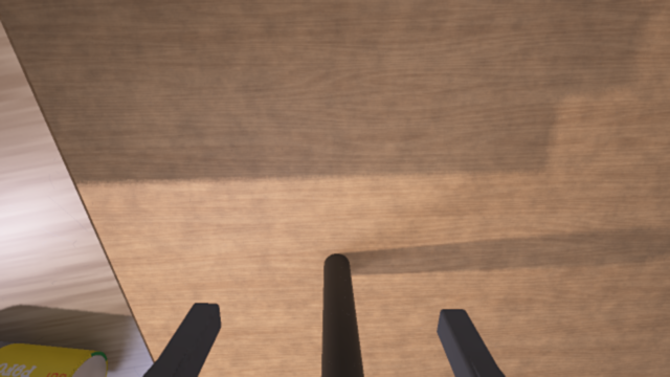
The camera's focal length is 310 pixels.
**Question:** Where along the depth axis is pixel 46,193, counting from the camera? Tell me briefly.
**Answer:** The camera sees pixel 46,193 at a depth of 4.8 inches.

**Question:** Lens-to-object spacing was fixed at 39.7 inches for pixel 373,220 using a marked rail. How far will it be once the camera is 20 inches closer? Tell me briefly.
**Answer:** That comes to 19.7 inches.

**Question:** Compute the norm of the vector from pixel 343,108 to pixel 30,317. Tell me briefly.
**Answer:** A straight line from pixel 343,108 to pixel 30,317 would be 32.8 inches long.

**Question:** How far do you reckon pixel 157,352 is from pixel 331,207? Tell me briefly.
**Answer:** As the crow flies, pixel 157,352 to pixel 331,207 is 34.2 inches.

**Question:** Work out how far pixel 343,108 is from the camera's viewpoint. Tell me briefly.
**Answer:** Relative to the camera, pixel 343,108 sits at a depth of 35.5 inches.

